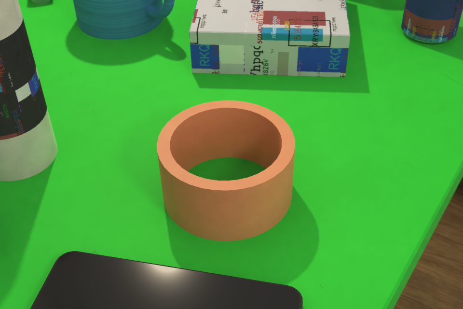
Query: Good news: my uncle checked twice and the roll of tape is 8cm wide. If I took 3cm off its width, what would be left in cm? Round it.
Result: 5cm
